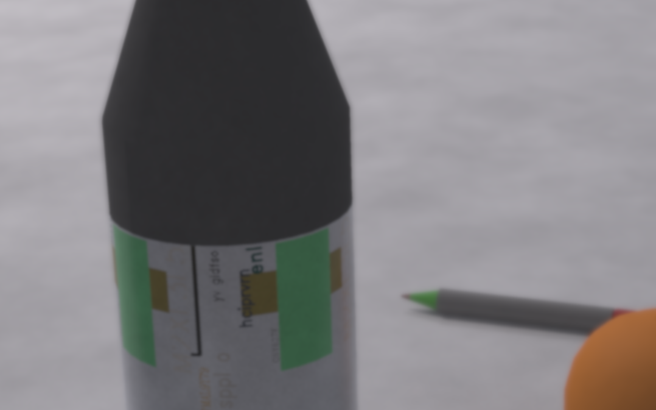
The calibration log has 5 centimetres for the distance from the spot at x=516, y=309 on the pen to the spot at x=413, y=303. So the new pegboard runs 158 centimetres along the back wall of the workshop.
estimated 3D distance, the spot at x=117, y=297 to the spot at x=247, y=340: 4 centimetres
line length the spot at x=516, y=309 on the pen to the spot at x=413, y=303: 5 centimetres
